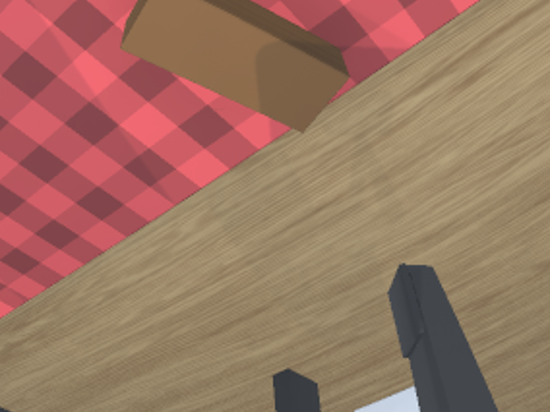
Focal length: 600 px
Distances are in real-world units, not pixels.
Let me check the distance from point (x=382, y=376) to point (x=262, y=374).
19.7 inches
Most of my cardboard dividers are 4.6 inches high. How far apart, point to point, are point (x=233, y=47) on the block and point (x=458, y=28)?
45.3 inches
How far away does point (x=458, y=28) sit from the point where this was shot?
48.2 inches
